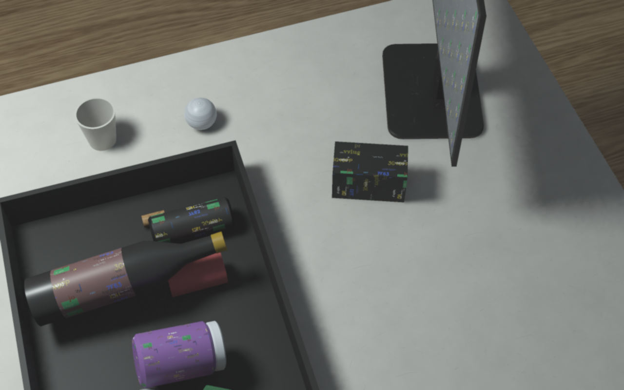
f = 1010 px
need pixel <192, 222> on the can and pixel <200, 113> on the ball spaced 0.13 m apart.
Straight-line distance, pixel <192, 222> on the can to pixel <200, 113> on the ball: 0.22 m.
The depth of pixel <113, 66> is 2.69 m.
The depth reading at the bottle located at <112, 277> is 1.49 m.
